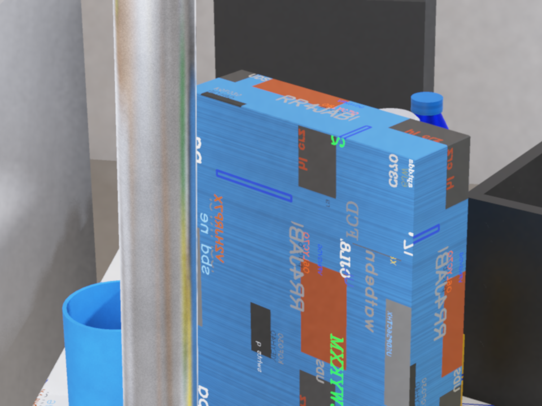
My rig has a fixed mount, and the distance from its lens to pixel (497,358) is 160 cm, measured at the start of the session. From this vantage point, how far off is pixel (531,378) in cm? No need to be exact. 159
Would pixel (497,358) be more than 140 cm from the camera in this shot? Yep.
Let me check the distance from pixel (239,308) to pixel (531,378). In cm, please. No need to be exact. 32
